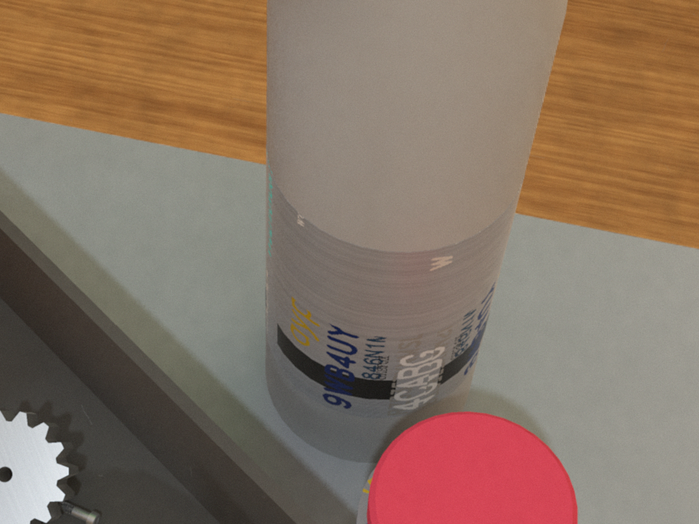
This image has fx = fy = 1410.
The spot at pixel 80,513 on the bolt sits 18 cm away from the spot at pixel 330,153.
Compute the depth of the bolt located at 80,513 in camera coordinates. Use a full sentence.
In camera coordinates, the bolt located at 80,513 has a depth of 46.9 cm.
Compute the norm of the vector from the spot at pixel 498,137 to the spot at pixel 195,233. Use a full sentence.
Going straight from the spot at pixel 498,137 to the spot at pixel 195,233 covers 21.4 cm.
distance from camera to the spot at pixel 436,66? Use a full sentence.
The depth of the spot at pixel 436,66 is 32.6 cm.
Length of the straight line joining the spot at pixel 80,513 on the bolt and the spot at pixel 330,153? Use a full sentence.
The Euclidean distance from the spot at pixel 80,513 on the bolt to the spot at pixel 330,153 measures 18 cm.
